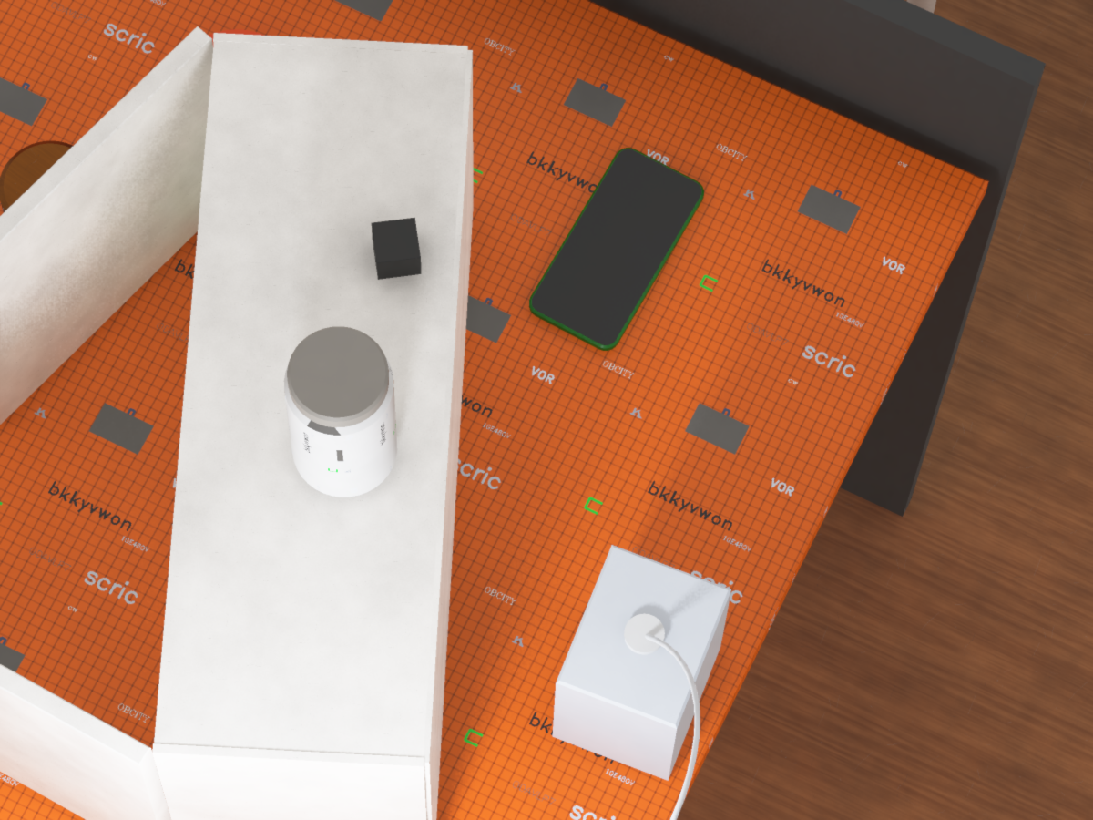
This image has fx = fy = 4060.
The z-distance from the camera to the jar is 8.4 feet.
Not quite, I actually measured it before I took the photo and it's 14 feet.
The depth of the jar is 14 feet.
